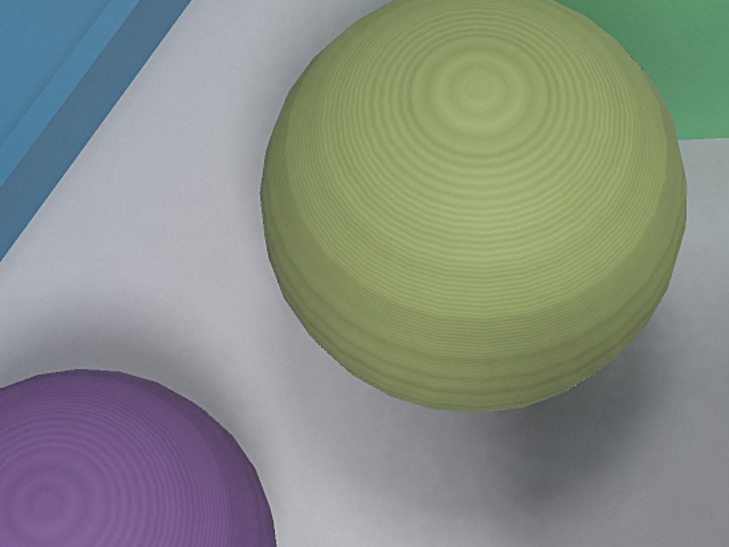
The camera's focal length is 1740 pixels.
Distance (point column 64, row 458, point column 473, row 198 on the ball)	7 centimeters
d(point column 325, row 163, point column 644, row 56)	7 centimeters
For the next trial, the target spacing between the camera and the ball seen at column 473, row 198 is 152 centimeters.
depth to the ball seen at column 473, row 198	24 centimeters
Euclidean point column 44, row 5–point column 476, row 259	12 centimeters
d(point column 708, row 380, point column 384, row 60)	9 centimeters
